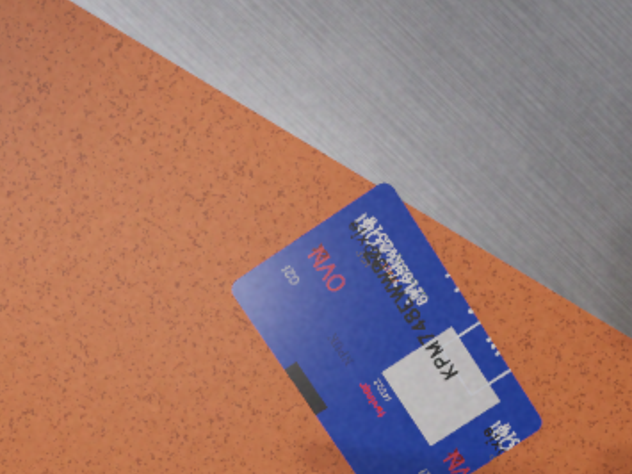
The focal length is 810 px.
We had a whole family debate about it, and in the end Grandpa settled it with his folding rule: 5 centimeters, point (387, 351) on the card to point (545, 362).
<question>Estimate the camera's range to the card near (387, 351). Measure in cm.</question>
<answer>25 centimeters from the camera.</answer>
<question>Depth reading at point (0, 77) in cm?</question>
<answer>The depth is 24 centimeters.</answer>
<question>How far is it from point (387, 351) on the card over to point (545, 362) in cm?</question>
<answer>Straight line: 5 centimeters.</answer>
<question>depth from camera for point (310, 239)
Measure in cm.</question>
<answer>It's 25 centimeters away.</answer>
